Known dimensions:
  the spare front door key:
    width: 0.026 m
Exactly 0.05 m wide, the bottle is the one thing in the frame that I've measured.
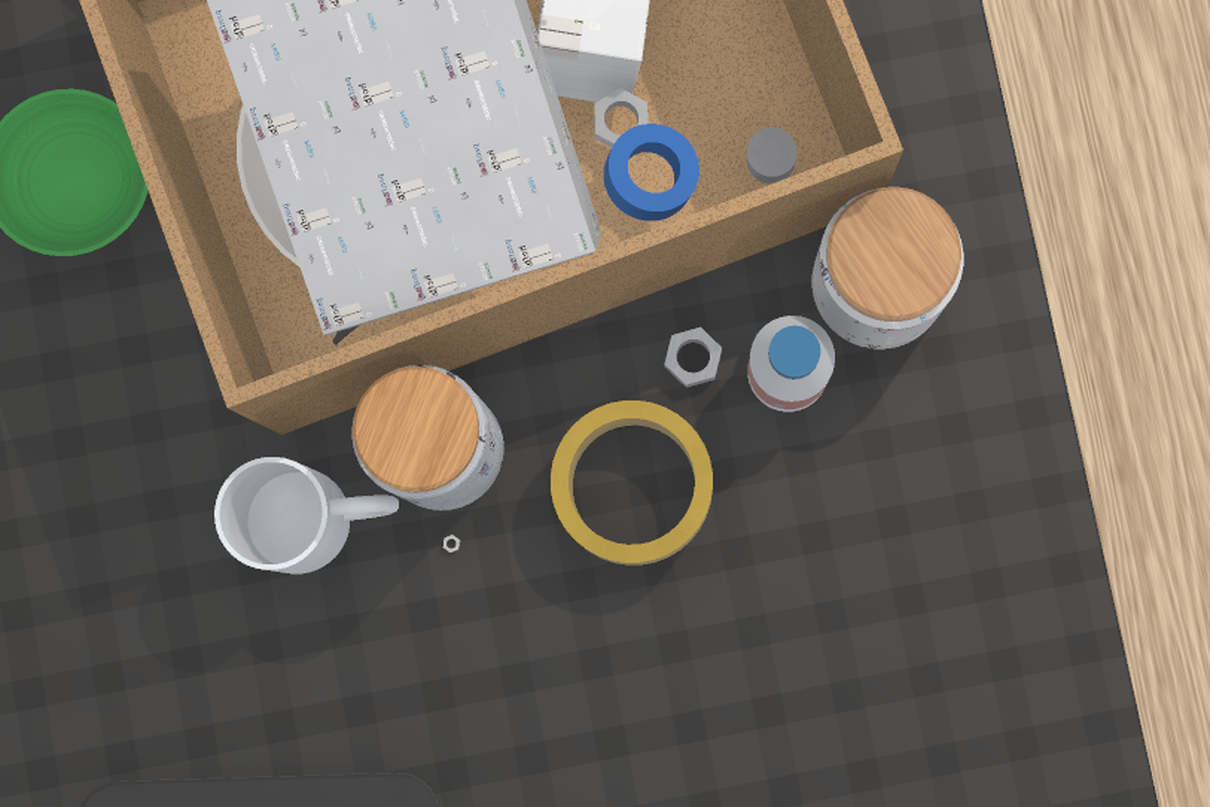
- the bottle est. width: 0.05 m
